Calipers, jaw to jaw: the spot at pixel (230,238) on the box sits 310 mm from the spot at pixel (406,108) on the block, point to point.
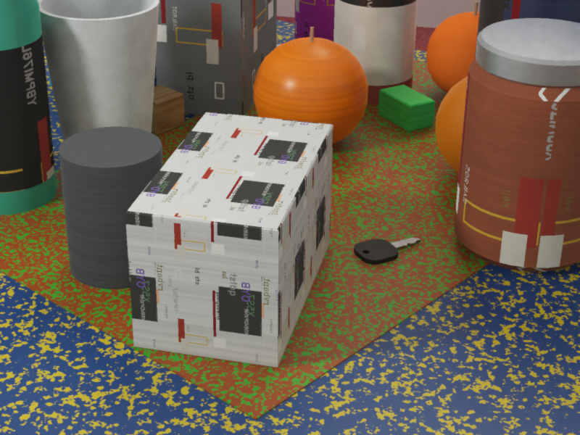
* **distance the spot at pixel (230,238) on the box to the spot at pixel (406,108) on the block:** 310 mm
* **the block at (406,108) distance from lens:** 779 mm
